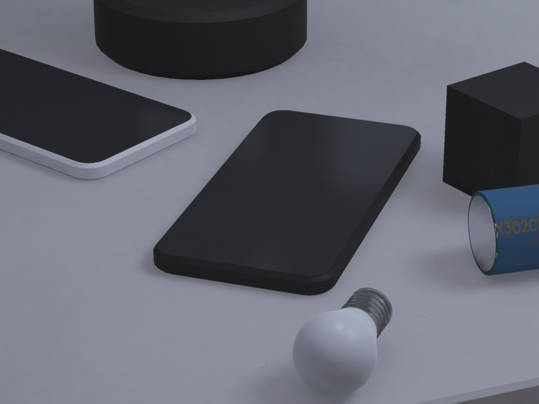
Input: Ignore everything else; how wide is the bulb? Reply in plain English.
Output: The physical width of the bulb comes out to 2.7 cm.
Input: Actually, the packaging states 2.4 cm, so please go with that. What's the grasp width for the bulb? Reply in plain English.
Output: The physical width of the bulb comes out to 2.4 cm.
